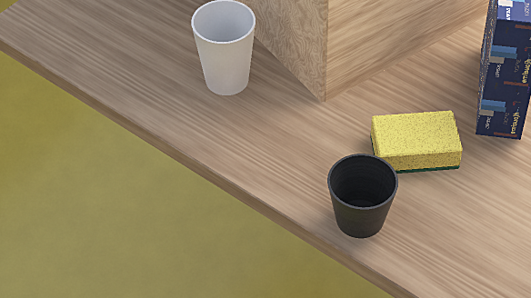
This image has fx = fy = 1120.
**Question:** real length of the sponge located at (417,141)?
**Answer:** Around 0.12 meters

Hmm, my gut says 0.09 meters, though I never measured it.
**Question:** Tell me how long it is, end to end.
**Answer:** Around 0.12 meters

